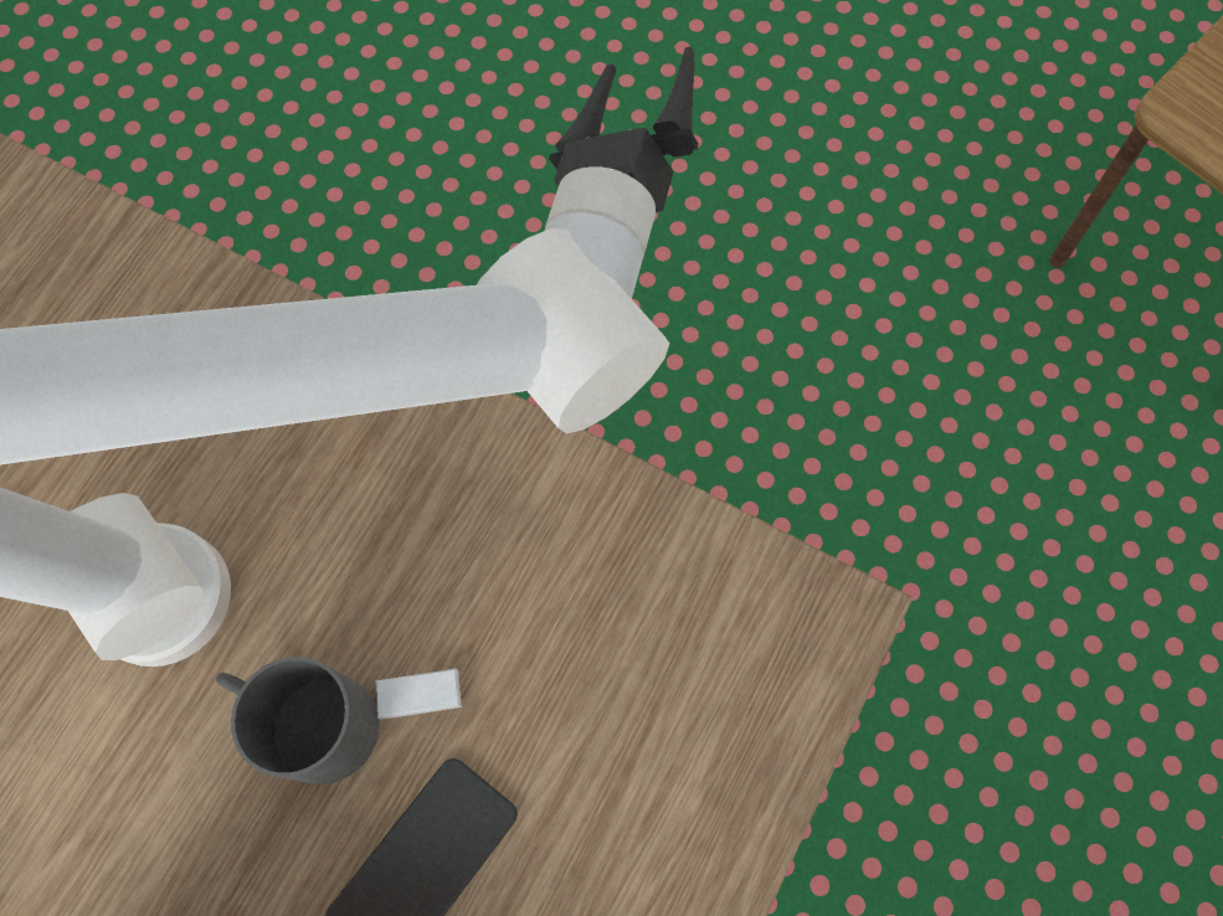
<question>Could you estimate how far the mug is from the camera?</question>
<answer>The camera depth at the mug is 40.1 inches.</answer>
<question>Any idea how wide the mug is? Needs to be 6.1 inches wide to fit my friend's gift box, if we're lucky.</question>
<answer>The physical width of the mug comes out to 4.2 inches.</answer>
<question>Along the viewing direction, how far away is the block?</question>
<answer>Measured from the camera, the block is 40 inches away.</answer>
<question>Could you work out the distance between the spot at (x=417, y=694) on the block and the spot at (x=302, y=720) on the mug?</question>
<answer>The Euclidean distance from the spot at (x=417, y=694) on the block to the spot at (x=302, y=720) on the mug measures 3.9 inches.</answer>
